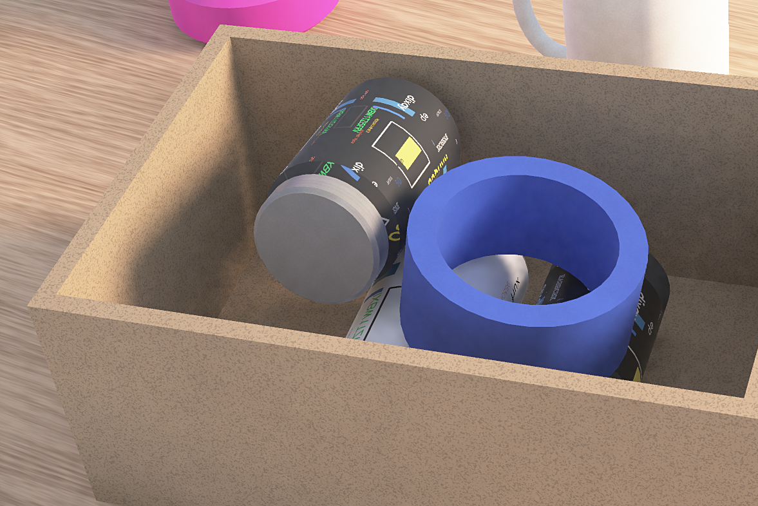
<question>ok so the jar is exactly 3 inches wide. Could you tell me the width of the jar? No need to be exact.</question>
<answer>That's given as 3 inches.</answer>
